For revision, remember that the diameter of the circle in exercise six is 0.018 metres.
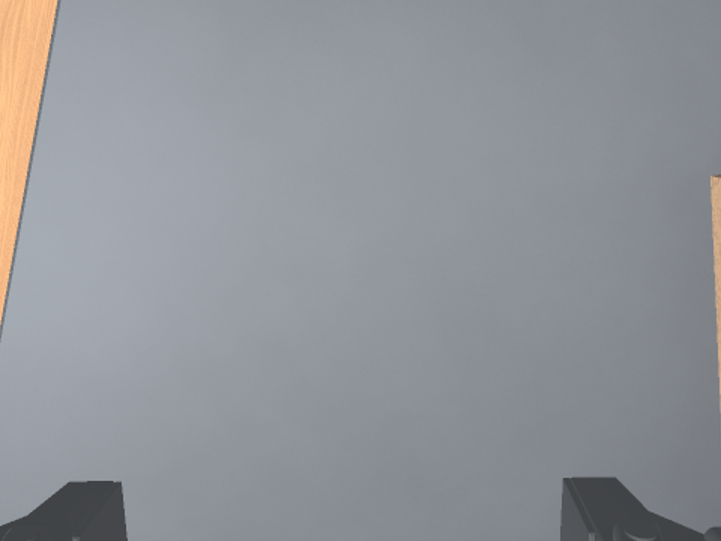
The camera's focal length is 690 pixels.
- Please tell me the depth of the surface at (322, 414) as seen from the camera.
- 0.232 metres
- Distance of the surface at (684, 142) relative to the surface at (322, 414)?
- 0.144 metres
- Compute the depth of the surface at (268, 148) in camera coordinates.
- 0.212 metres
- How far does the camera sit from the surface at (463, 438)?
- 0.231 metres
